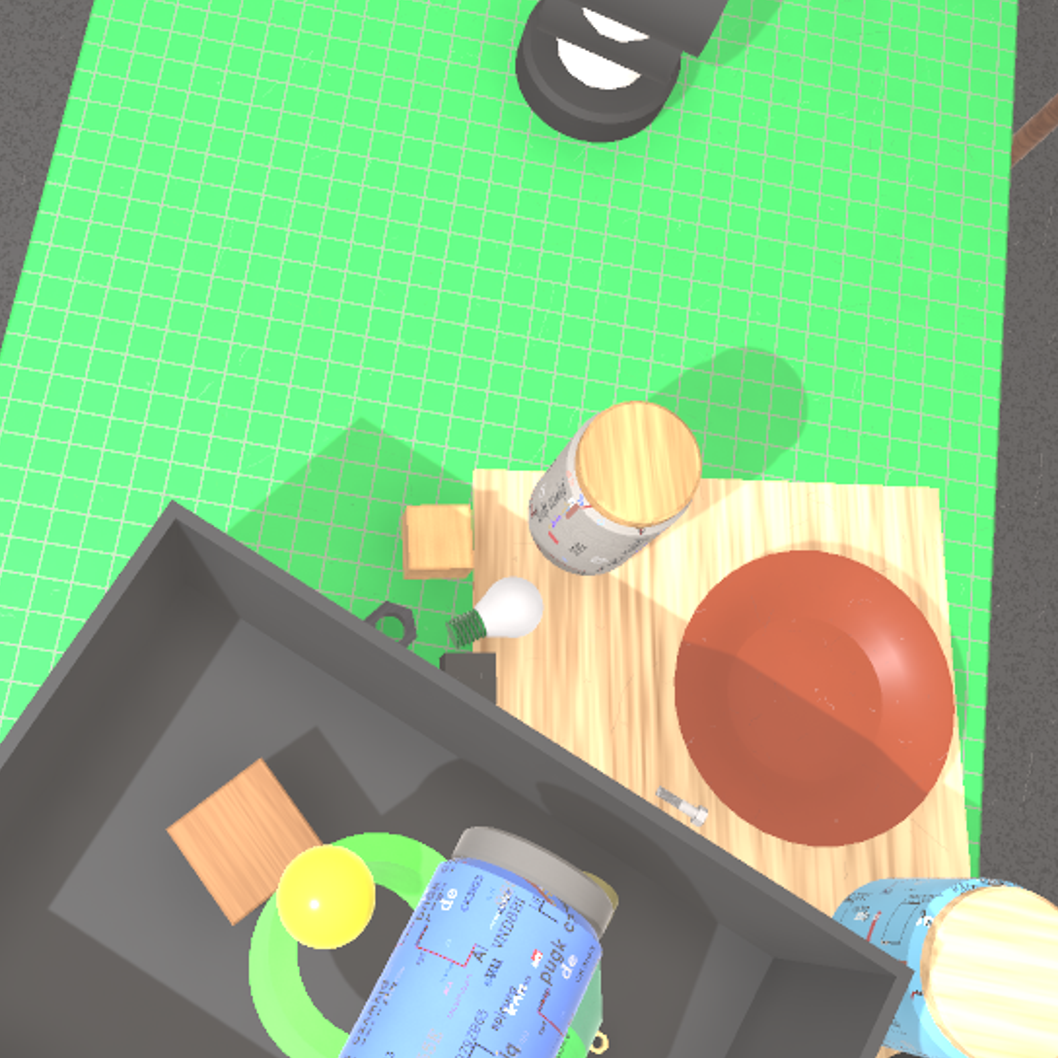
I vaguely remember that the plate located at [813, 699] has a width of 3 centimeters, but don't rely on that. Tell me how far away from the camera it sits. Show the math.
Physical size ≈ 15.6 cm
Edges: (675, 698), (952, 698)
Size in the image = 952 − 675 = 277 px
Focal length ≈ 1610 px
Depth = focal length × physical size / size in the image = 1610 × 15.6 / 277 = 90.7 cm
